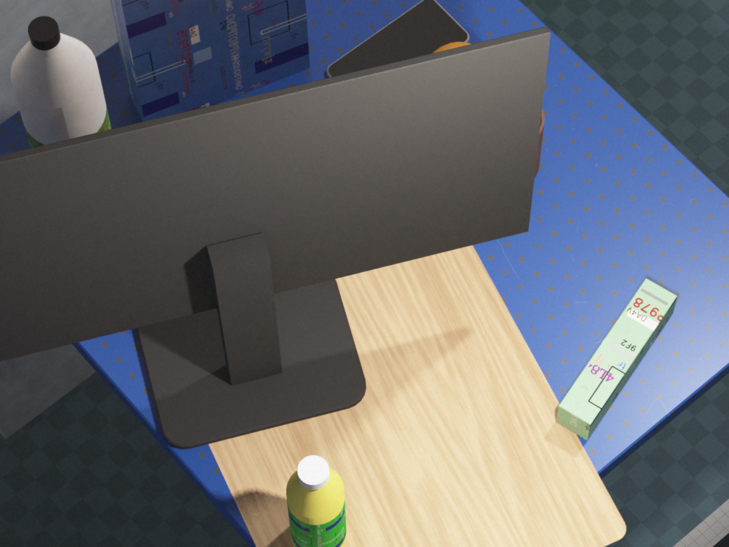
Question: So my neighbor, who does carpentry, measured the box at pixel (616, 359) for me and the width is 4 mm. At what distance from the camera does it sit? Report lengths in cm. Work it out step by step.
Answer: 4 mm can't be right, so I'll go by the picture.
Actual size: about 4.5 cm
Edges: (598, 347), (634, 370)
Apparent size = sqrt((634 - 598)^2 + (370 - 347)^2) = 43 px
Focal length: about 2250 px
Depth = focal length * actual size / apparent size = 2250 * 4.5 / 43 = 235.5 cm
